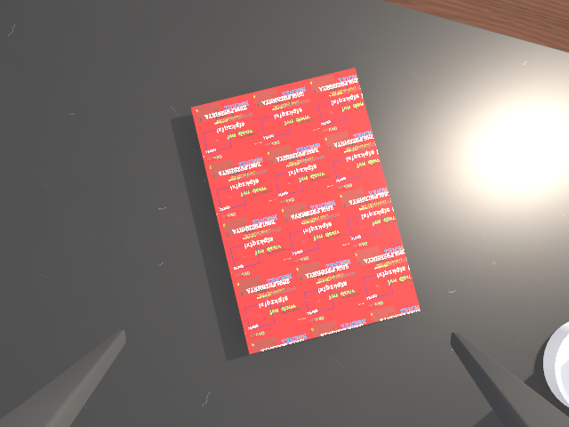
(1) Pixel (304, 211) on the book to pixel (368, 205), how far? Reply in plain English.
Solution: Roughly 6 cm in a straight line.
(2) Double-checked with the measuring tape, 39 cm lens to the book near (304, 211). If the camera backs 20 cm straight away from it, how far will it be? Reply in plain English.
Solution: That comes to 59 cm.
